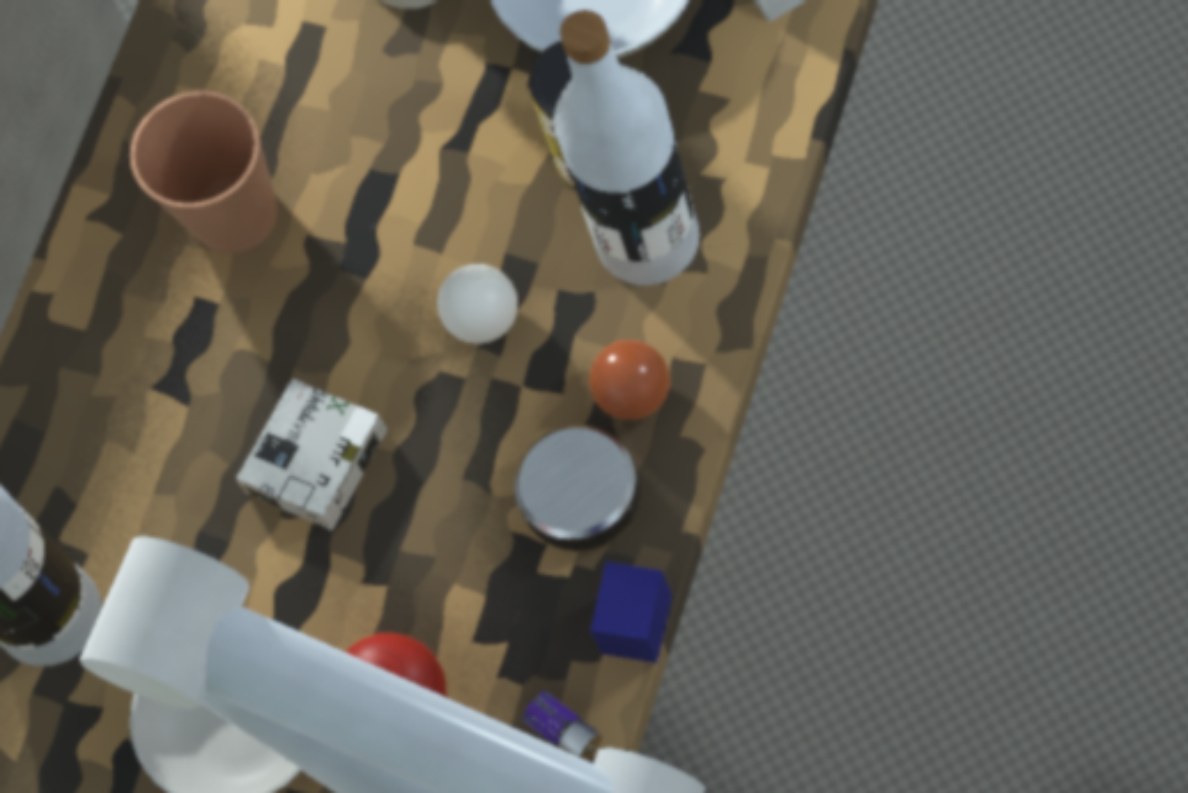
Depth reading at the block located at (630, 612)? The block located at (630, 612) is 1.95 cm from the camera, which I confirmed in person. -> That 1.95 cm doesn't fit this picture. I'd estimate 1.95 meters.
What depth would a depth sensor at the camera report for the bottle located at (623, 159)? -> 1.92 meters.
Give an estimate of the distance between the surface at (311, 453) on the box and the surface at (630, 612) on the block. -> 0.27 meters.
